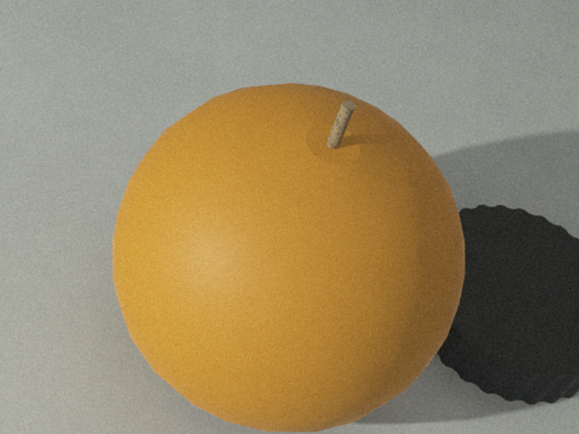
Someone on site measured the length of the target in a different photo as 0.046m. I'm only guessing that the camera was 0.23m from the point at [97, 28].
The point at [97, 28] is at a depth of 0.293m.
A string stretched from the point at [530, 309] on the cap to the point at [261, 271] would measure 0.099m.
